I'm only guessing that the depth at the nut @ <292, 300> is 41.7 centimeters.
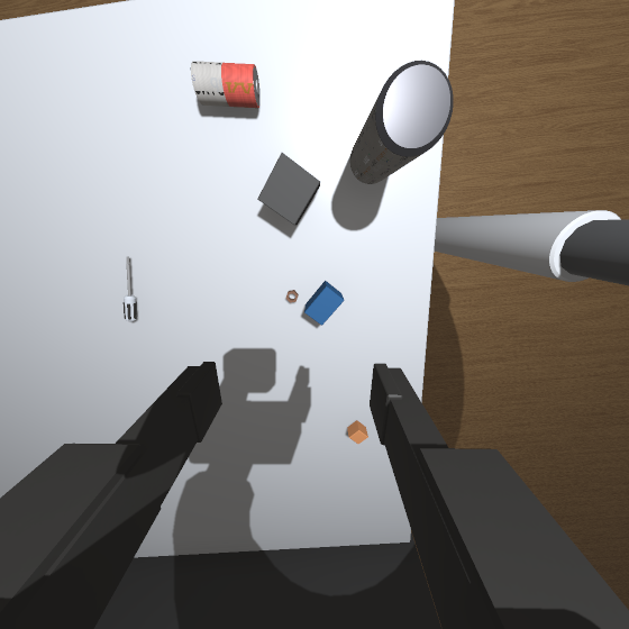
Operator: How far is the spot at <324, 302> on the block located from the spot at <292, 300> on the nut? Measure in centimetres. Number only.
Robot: 5.3
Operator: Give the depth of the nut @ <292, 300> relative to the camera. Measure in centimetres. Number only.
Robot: 33.7
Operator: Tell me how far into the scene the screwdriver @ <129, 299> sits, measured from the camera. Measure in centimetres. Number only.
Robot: 33.2
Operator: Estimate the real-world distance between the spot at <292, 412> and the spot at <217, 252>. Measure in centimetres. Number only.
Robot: 30.2
